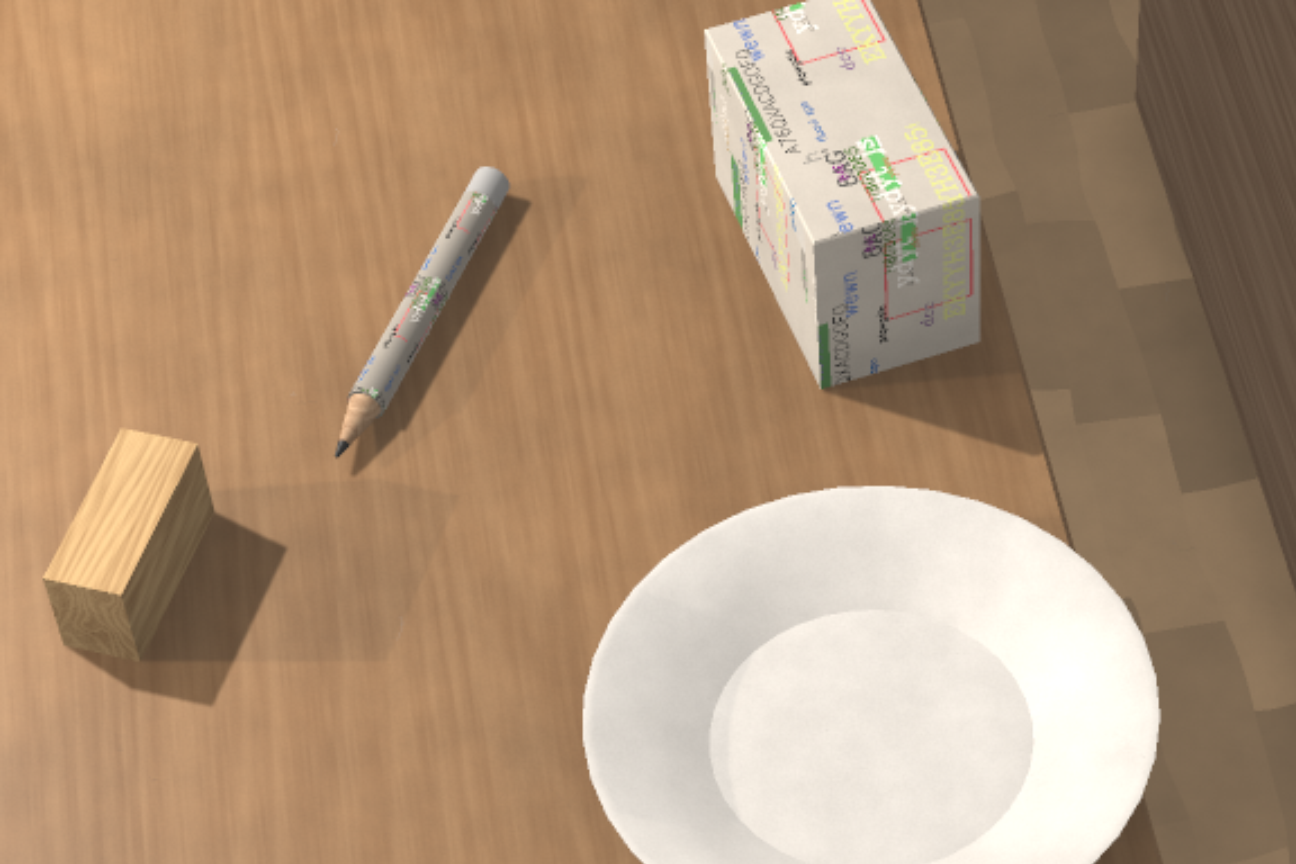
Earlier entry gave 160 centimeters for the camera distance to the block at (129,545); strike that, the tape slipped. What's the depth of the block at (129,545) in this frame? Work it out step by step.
Physical size: about 7.9 cm
Endpoints: (78, 646), (180, 441)
Apparent size = sqrt((180 - 78)^2 + (646 - 441)^2) = 229 px
Focal length: about 3780 px
Depth = focal length * physical size / apparent size = 3780 * 7.9 / 229 = 130.4 cm
